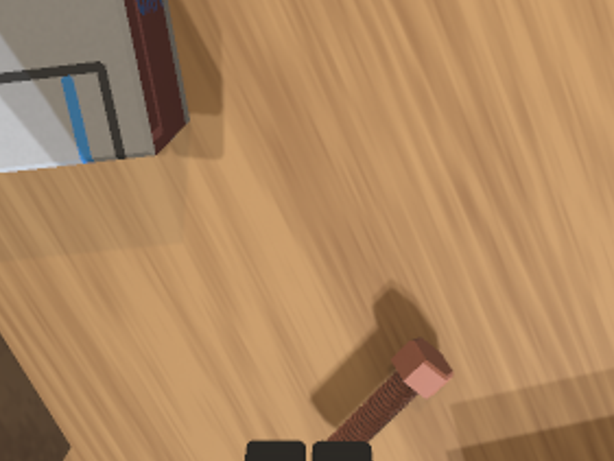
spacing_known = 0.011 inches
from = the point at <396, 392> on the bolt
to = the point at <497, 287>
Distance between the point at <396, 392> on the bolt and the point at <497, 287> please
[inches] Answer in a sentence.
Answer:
It looks closer to 1 inch, so I'd double-check that 0.011 inches.
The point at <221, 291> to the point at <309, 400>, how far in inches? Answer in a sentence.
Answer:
I'd say 1 inch.
